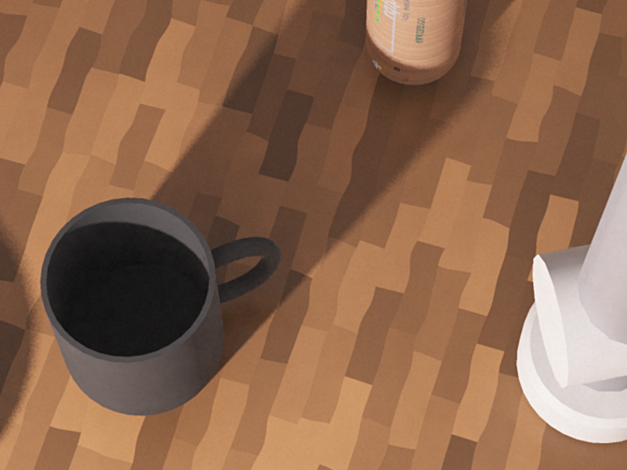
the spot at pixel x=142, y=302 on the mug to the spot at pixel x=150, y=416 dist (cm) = 6.2
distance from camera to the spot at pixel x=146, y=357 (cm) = 104.9
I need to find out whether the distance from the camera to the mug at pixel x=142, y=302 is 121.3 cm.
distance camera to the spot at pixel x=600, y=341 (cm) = 102.3
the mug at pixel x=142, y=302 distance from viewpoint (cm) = 115.4
